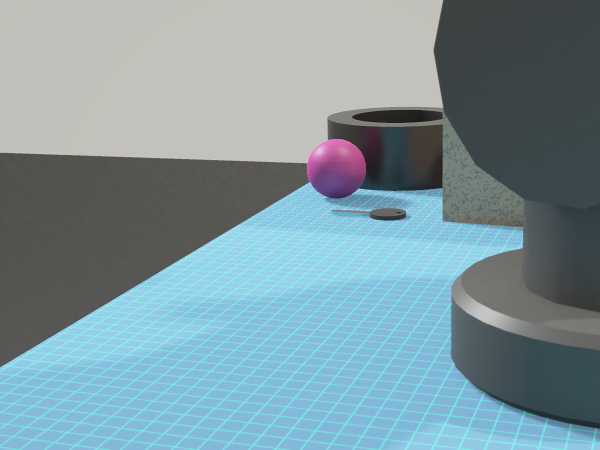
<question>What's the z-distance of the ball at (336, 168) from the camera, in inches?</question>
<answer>29.1</answer>
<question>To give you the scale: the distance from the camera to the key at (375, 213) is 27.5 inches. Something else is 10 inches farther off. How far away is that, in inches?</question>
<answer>37.5</answer>
